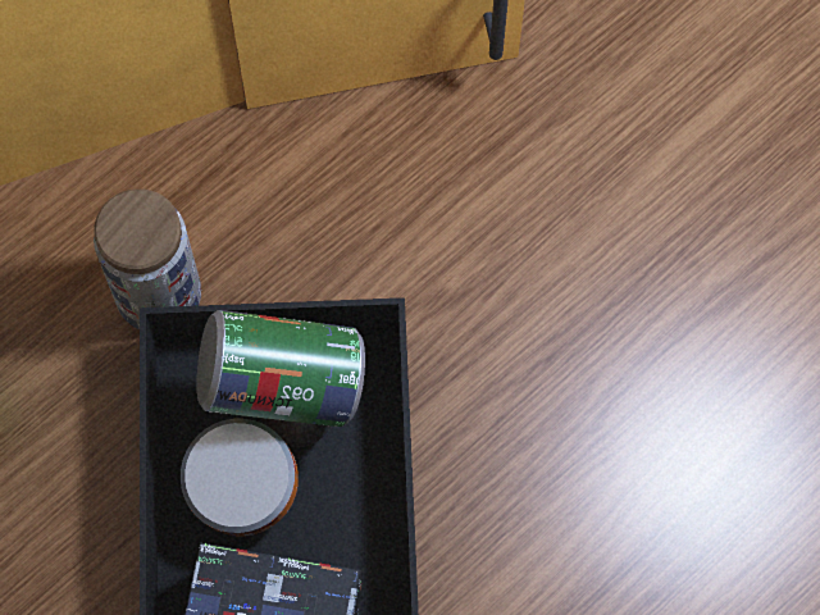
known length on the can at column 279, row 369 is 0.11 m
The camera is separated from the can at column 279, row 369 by 1.35 m.
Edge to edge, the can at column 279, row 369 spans 0.07 m.
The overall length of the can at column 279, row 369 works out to 0.11 m.
